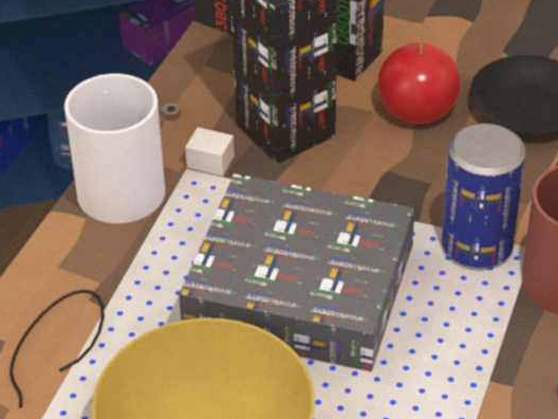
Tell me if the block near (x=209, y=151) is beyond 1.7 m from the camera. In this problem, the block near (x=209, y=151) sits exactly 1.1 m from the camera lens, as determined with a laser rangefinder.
No
